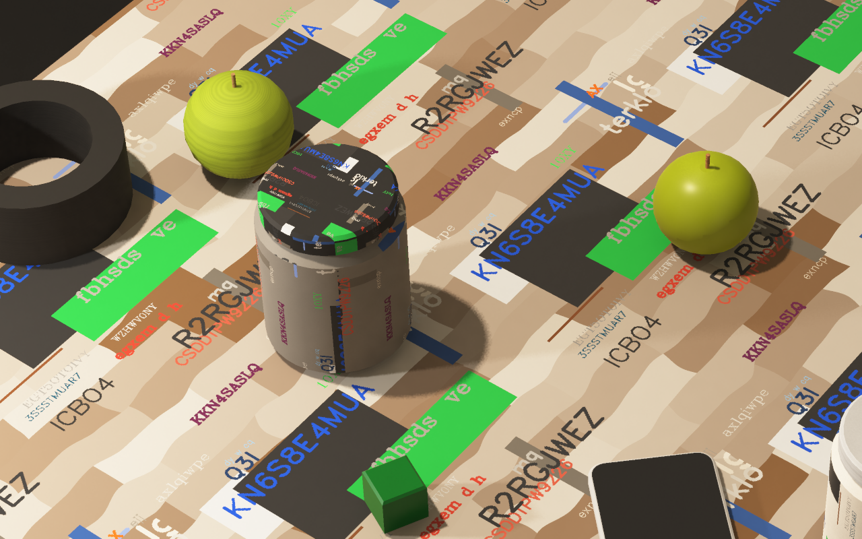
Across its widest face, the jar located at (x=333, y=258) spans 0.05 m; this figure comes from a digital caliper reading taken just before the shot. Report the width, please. 0.05 m wide.
